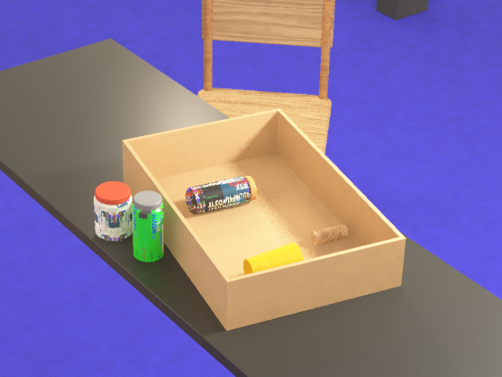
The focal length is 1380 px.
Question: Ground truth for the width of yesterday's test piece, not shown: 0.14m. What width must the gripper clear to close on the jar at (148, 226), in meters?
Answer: 0.06m

